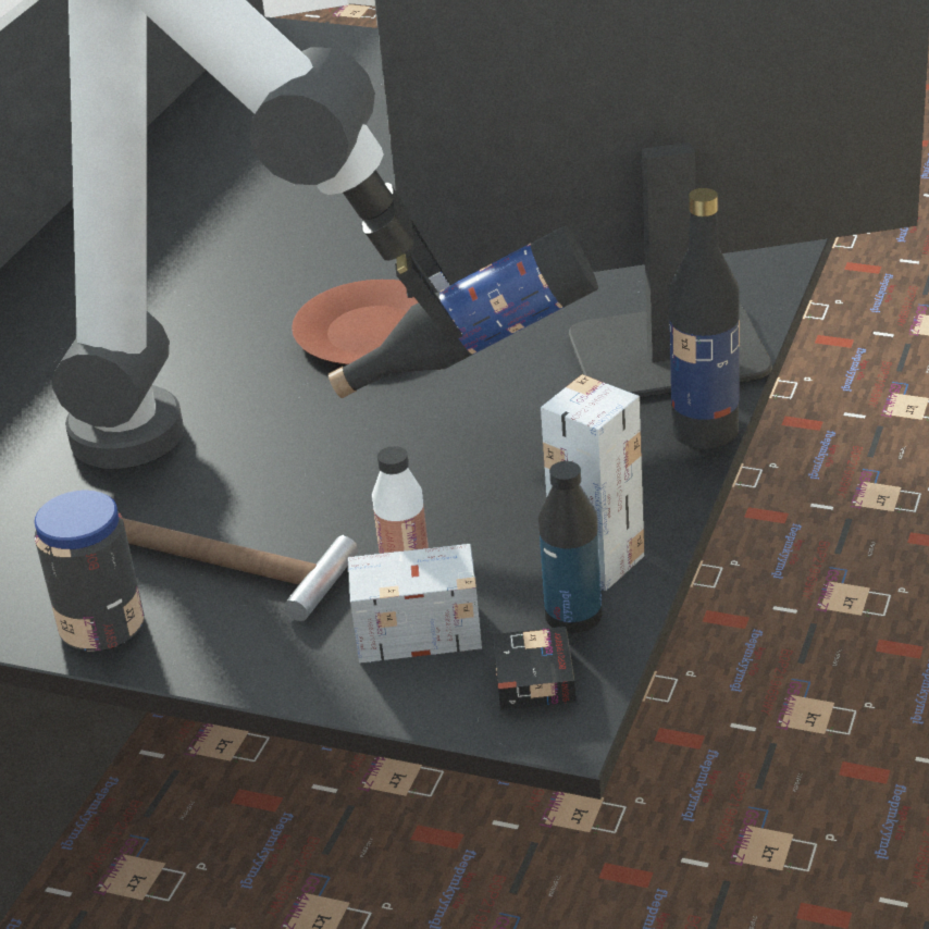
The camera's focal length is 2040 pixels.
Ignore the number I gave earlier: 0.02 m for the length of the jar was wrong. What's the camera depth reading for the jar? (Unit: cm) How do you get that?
True size ≈ 16.2 cm
Edges: (69, 492), (108, 649)
Apparent size = sqrt((108 - 69)^2 + (649 - 492)^2) = 162 px
Depth = focal length * true size / apparent size = 2040 * 16.2 / 162 = 204.0 cm
